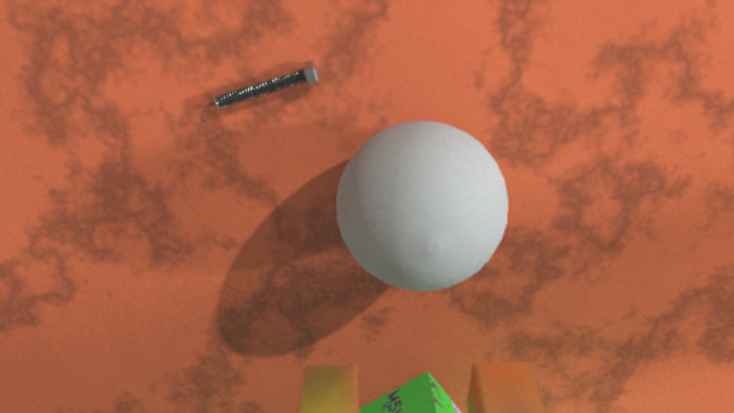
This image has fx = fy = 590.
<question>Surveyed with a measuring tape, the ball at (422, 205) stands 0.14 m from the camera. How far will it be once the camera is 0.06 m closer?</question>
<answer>0.08 m</answer>
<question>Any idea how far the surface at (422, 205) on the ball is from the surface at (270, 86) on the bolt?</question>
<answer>0.059 m</answer>
